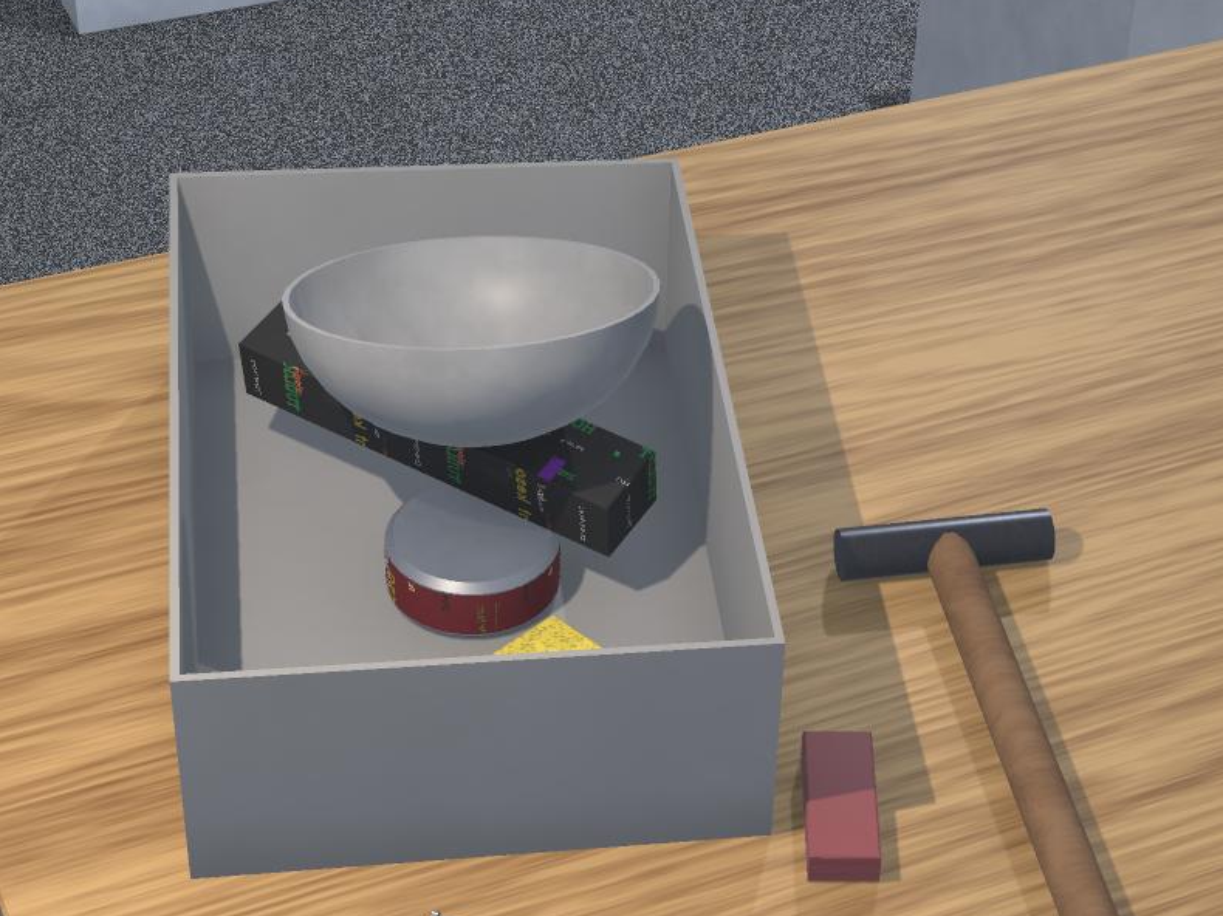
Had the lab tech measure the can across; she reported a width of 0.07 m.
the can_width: 0.07 m
